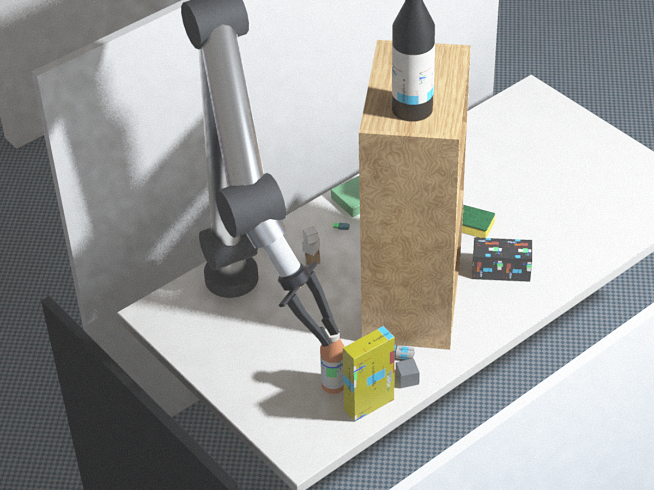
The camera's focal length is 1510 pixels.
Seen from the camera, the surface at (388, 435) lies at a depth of 3.72m.
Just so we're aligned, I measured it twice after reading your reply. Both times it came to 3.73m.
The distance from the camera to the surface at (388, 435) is 3.73m.
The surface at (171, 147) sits 3.27m from the camera.
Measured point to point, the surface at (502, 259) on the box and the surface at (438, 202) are 0.42m apart.
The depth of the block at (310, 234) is 3.26m.
